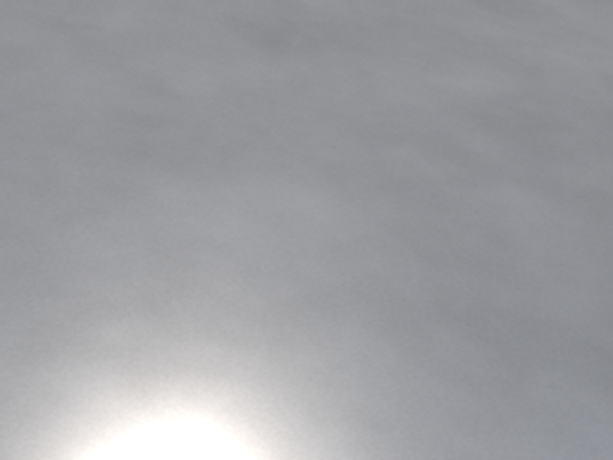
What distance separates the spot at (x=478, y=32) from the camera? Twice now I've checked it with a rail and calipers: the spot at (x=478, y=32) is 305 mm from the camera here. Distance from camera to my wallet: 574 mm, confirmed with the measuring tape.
305 mm.
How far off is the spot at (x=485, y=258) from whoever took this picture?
202 mm.
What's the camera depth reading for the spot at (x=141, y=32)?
263 mm.
